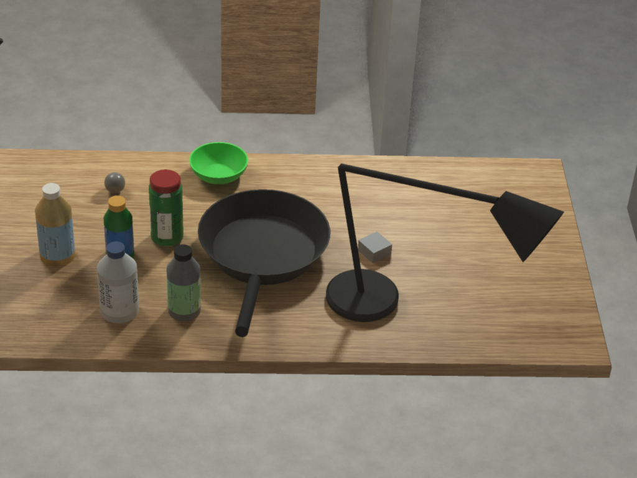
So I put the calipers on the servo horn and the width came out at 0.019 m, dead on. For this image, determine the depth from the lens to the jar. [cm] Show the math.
Actual size ≈ 5.9 cm
Edges: (149, 208), (182, 207)
Size in pixels = √((182 - 149)² + (208 - 207)²) = 33 px
Focal length ≈ 1470 px
Depth = focal length · actual size / size in pixels = 1470 · 5.9 / 33 = 262.8 cm
